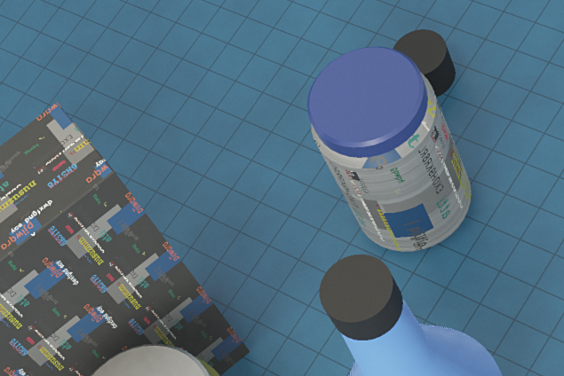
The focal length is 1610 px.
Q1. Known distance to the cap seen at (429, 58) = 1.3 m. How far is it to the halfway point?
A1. 0.65 m

